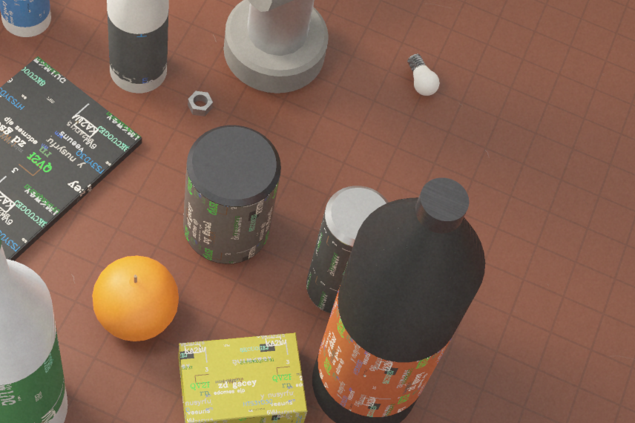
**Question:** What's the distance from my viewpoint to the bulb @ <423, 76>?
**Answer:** Around 115 centimetres

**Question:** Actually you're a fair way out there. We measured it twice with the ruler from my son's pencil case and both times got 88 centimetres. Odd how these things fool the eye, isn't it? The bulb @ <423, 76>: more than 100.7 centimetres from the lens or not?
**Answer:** No

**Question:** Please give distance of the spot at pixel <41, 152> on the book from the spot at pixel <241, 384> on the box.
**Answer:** Around 21 centimetres

